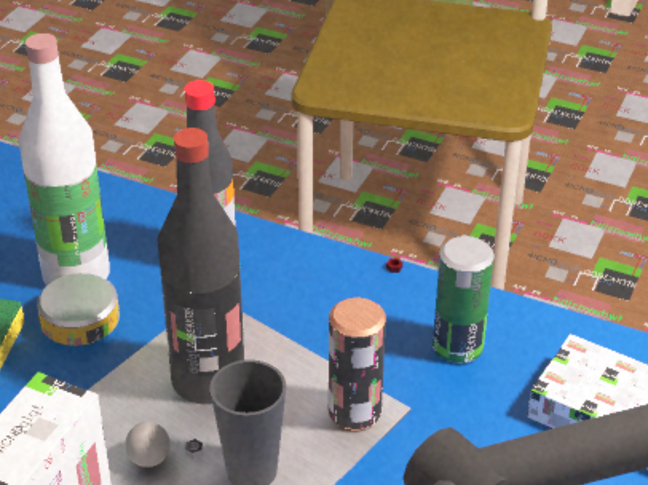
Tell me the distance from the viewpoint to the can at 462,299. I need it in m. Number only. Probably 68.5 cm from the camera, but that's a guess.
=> 1.314
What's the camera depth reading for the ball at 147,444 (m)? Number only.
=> 1.237
